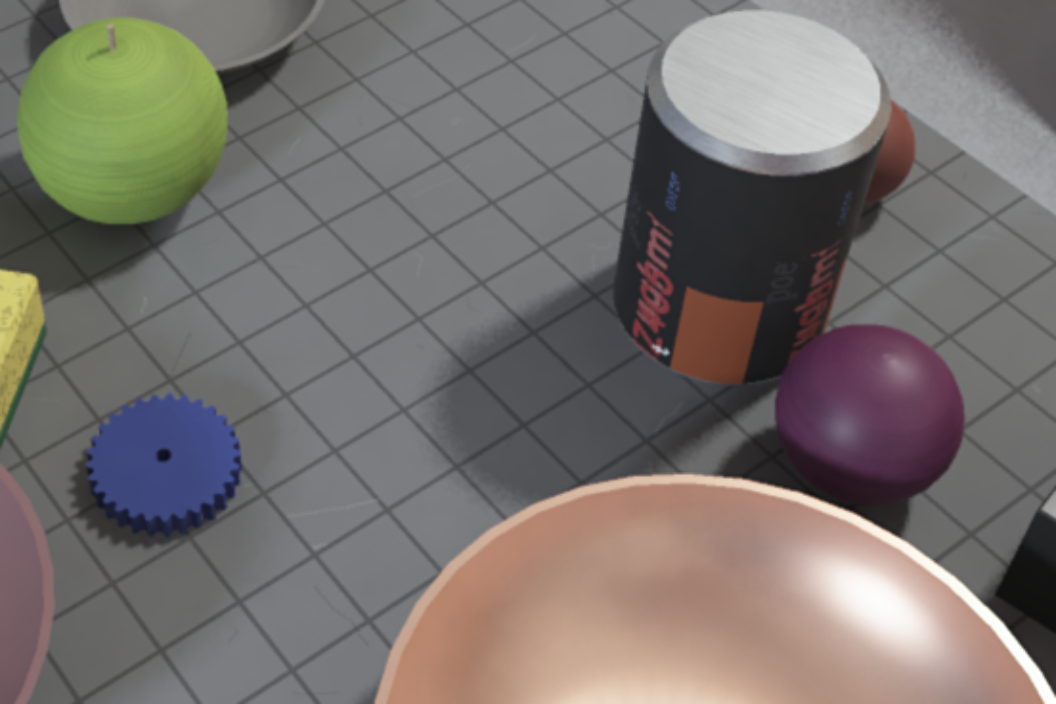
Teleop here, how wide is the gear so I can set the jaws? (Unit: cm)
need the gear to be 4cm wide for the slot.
My estimate is 5cm.

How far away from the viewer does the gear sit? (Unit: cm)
Looks like 56cm.

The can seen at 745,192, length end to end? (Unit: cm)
12cm or so.

